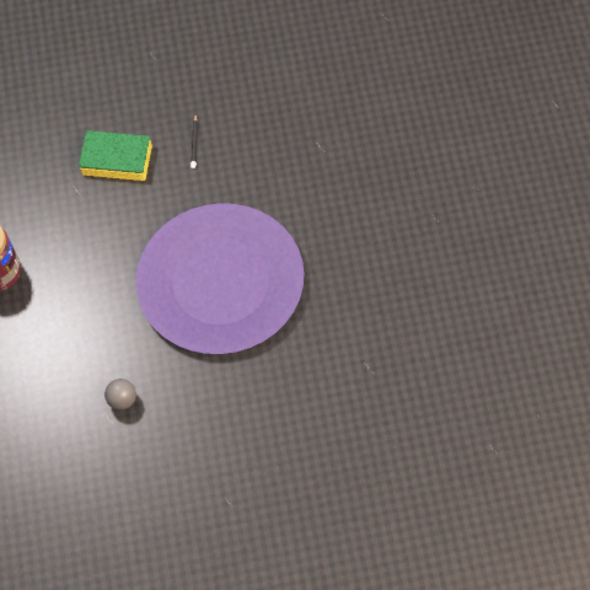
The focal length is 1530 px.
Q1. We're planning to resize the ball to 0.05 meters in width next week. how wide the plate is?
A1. About 0.24 meters.

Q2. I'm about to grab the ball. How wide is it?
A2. About 0.04 meters.

